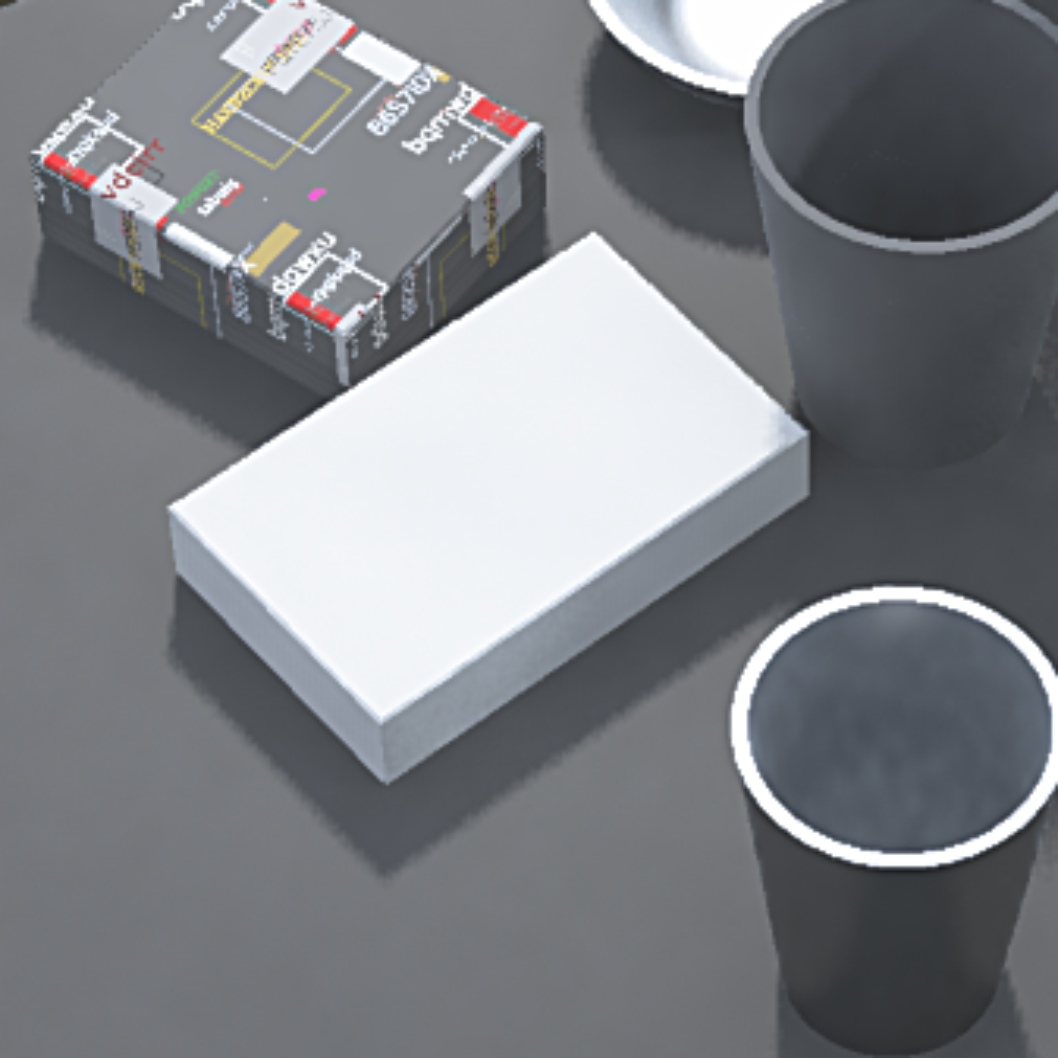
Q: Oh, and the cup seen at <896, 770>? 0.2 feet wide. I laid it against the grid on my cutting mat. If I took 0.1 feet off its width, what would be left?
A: 0.1 feet
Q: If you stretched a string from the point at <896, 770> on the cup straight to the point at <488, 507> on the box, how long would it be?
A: approx. 0.4 feet
